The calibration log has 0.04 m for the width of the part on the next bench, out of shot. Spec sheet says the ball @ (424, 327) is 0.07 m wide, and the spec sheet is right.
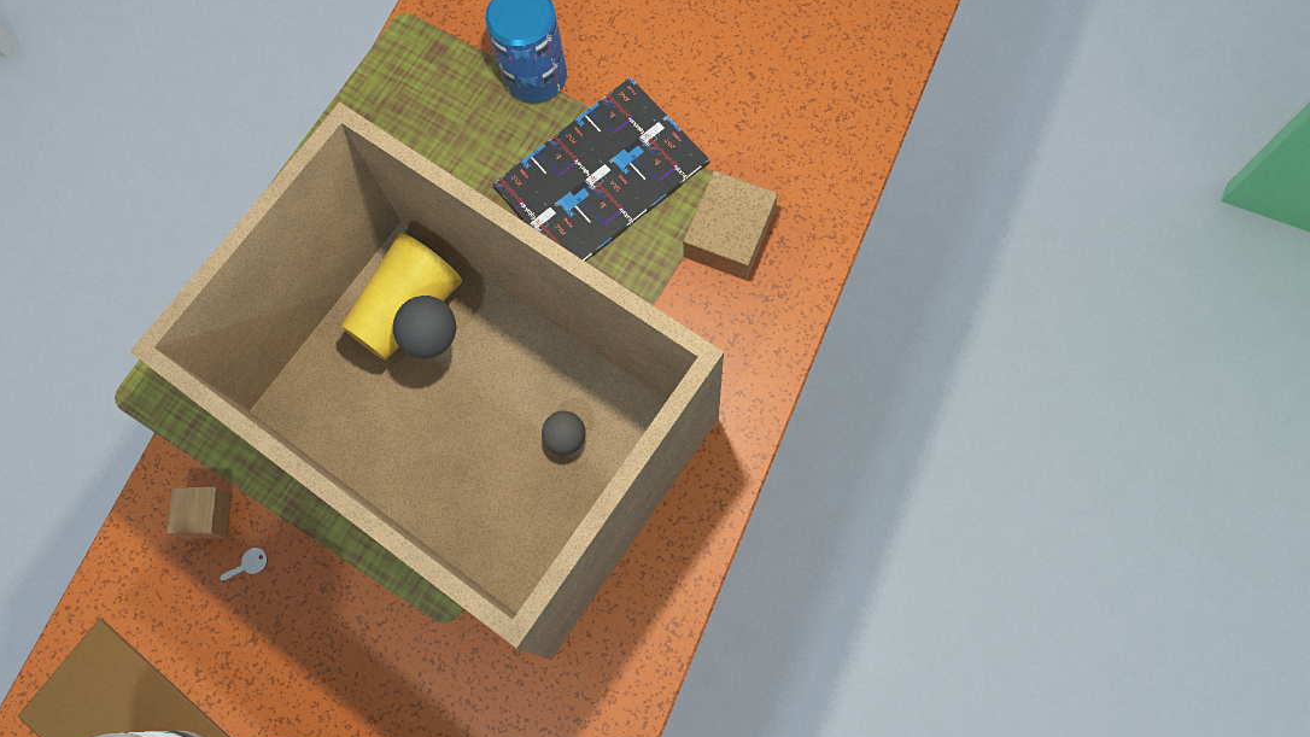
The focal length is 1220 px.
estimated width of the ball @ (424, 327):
0.07 m.
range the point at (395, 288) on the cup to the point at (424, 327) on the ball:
0.08 m.
